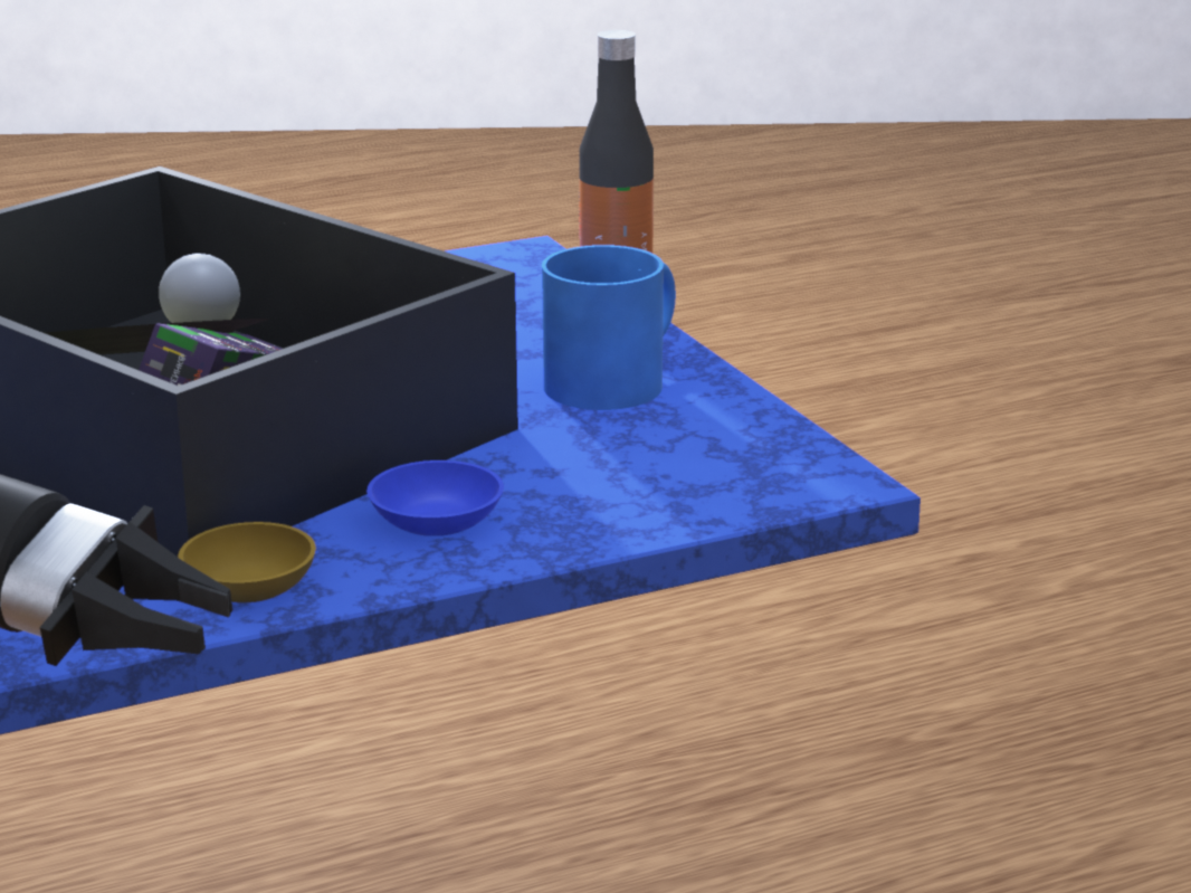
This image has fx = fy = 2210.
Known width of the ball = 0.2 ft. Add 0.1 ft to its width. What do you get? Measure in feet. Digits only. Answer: 0.3
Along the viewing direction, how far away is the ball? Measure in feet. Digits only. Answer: 5.6
